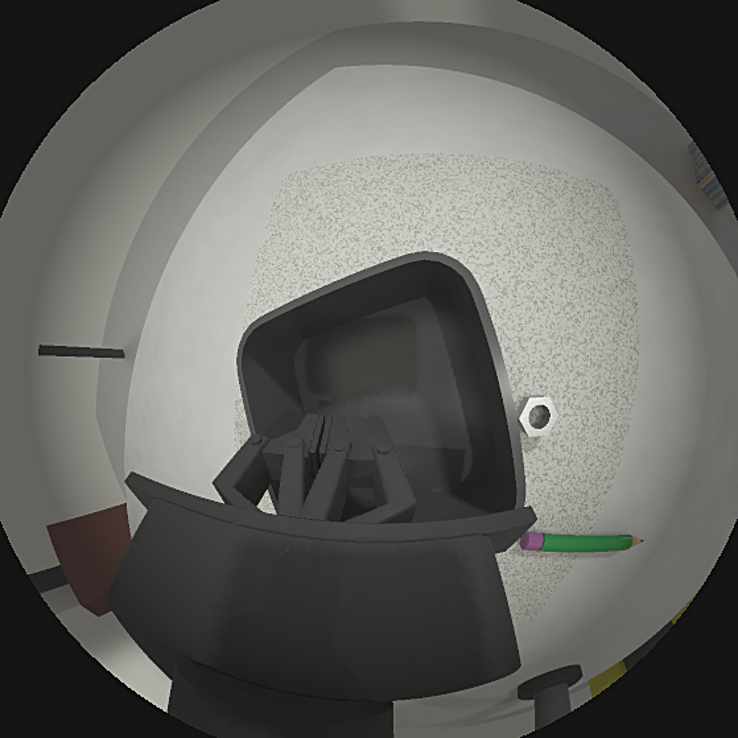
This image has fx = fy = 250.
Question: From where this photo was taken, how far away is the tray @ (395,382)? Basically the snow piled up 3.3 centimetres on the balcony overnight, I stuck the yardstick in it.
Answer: around 12.9 centimetres

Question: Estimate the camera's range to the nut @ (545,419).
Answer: around 10.2 centimetres

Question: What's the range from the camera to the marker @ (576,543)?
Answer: around 8.5 centimetres

